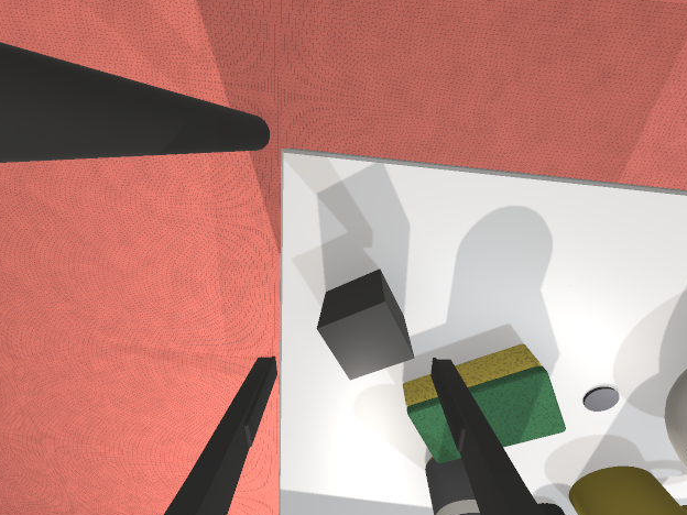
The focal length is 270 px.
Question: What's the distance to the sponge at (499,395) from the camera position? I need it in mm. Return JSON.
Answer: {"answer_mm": 181}

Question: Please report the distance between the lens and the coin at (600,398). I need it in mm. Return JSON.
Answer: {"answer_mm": 210}

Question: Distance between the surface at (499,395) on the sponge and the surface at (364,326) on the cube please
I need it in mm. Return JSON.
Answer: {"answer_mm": 111}

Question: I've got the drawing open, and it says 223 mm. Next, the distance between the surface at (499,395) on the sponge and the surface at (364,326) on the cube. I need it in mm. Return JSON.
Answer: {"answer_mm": 223}

